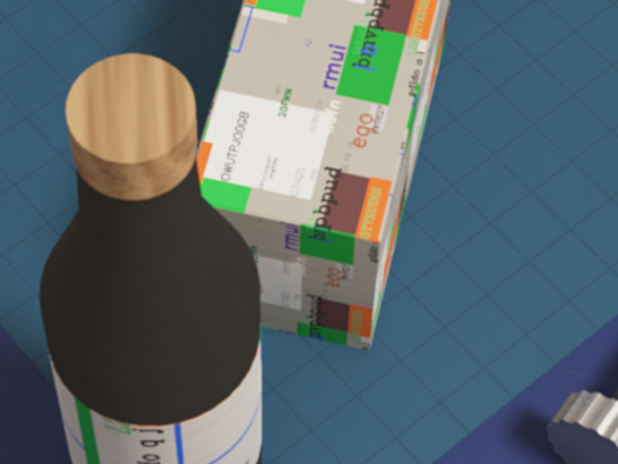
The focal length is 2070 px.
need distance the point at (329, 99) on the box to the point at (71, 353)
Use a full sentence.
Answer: The direct distance between the point at (329, 99) on the box and the point at (71, 353) works out to 6 inches.
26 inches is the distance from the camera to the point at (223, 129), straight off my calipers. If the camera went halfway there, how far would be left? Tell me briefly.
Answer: It works out to 13 inches.
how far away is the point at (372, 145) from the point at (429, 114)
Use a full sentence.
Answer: Going straight from the point at (429, 114) to the point at (372, 145) covers 4.1 inches.
